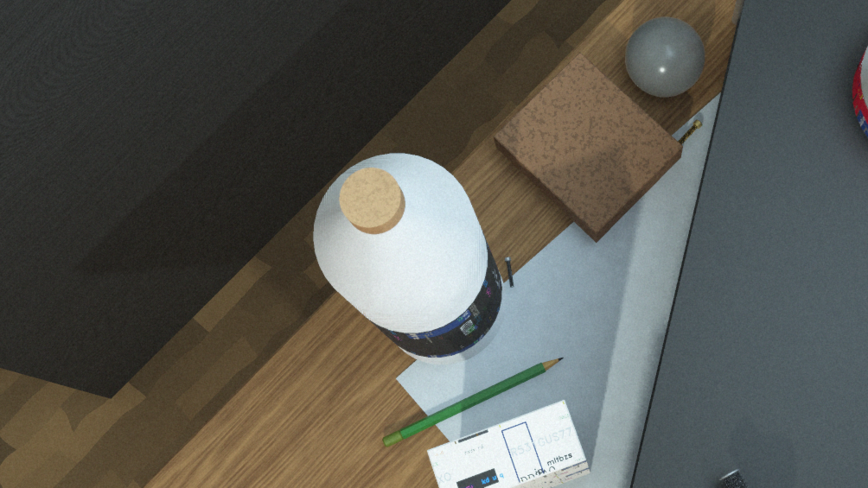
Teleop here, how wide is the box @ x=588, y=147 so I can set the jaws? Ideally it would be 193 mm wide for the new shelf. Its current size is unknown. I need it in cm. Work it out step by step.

Distance from the camera ≈ 97.2 cm
Endpoints: (535, 95), (641, 196)
Size in pixels = √((641 - 535)² + (196 - 95)²) = 146 px
Focal length ≈ 1400 px
True size = distance from the camera · size in pixels / focal length = 97.2 · 146 / 1400 = 10.1 cm
